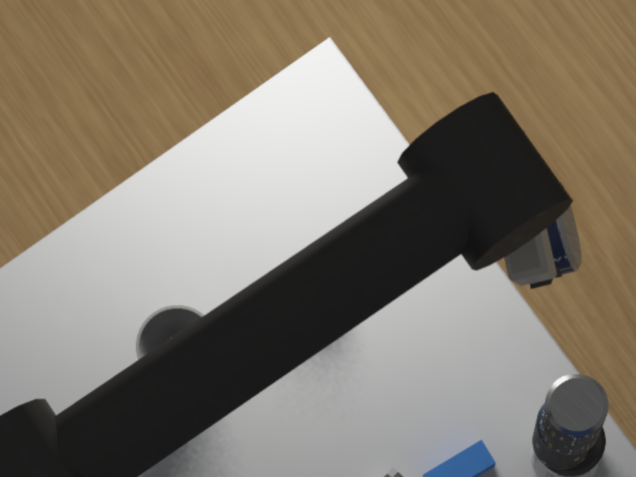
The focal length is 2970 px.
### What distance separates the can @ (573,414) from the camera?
248 cm

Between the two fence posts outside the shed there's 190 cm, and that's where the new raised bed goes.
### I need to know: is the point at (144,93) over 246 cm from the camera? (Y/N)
Y

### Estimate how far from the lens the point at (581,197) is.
370 cm

